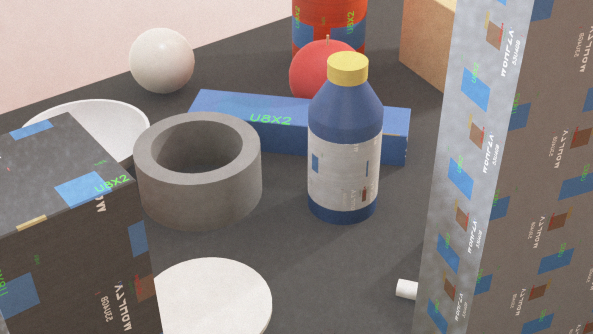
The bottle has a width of 2.2 inches.
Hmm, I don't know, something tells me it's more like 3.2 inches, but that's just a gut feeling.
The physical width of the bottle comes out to 2.2 inches.
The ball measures 2.6 inches across.
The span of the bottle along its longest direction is 5.6 inches.
